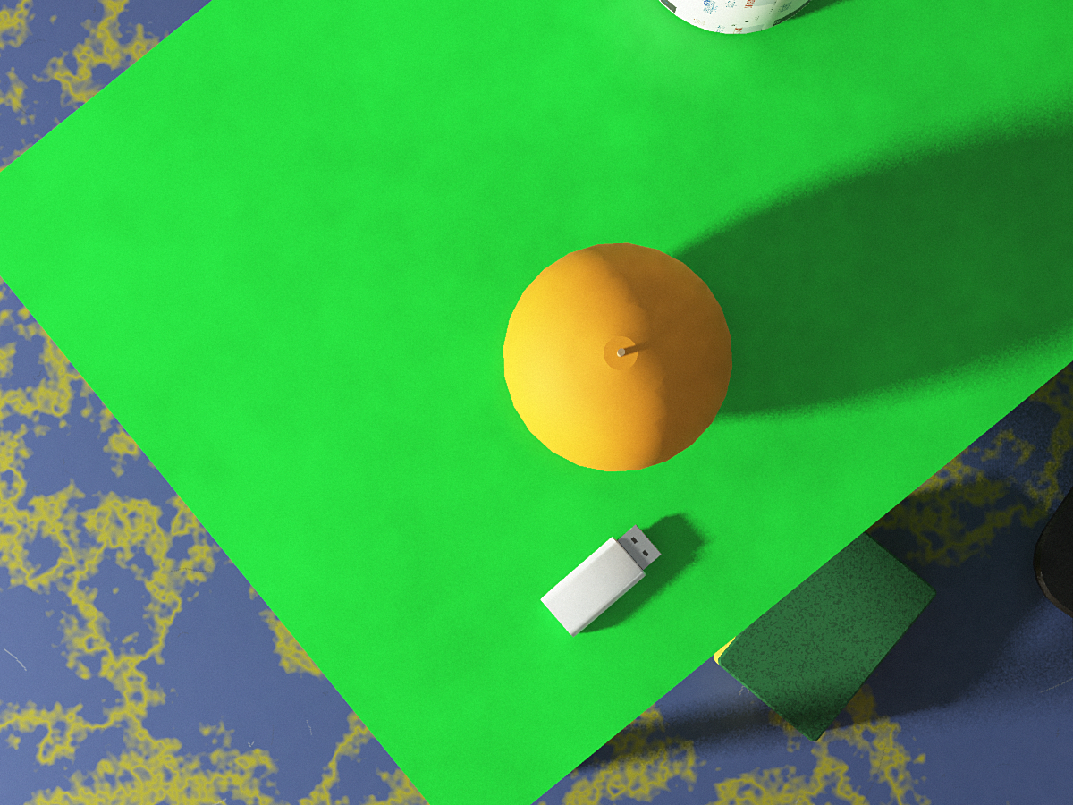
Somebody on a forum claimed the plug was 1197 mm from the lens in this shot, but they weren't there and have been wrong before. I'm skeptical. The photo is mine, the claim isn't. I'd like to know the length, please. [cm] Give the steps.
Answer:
Distance from the camera ≈ 104.0 cm
Opposite edges: (557, 617), (648, 538)
Size in the image = √((648 − 557)² + (617 − 538)²) = 121 px
Focal length ≈ 2910 px
Real size = distance from the camera × size in the image ÷ focal length = 104.0 × 121 ÷ 2910 = 4.3 cm
